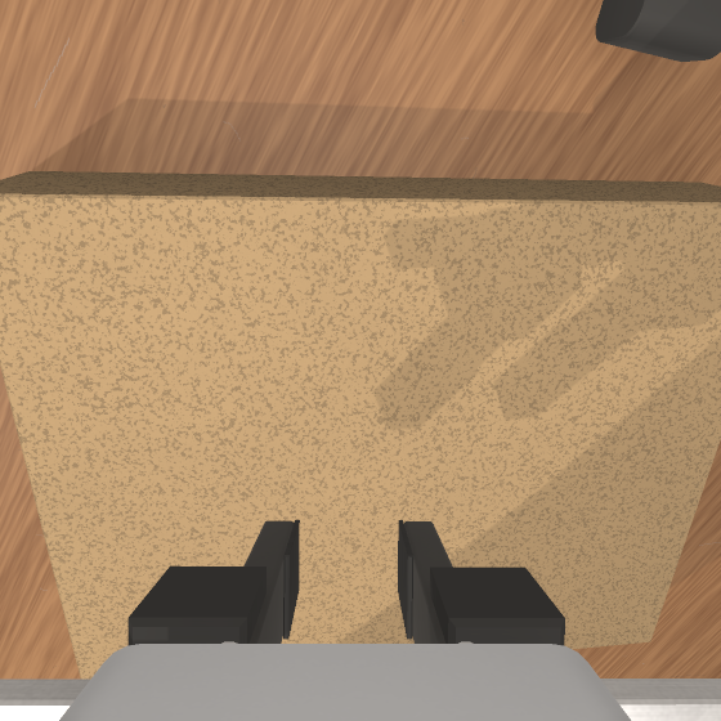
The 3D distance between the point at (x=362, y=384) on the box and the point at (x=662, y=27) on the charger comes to 0.14 m.
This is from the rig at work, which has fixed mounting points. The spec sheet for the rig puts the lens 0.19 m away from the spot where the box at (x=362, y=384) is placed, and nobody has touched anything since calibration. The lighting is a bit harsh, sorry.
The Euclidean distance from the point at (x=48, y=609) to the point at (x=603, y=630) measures 0.26 m.
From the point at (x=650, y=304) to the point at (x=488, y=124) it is 0.09 m.
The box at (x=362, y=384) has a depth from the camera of 0.19 m.
